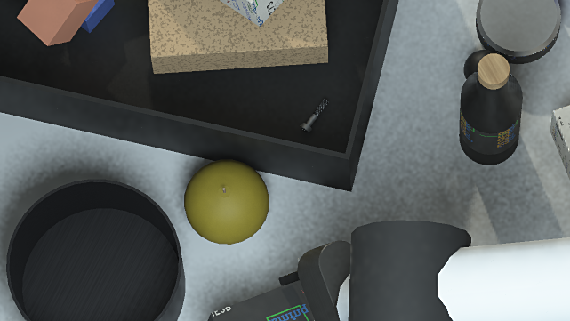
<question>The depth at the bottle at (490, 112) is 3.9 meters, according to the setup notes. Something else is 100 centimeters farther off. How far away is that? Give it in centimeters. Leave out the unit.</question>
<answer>490</answer>
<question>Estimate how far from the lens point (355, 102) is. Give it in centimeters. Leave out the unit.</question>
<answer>410</answer>
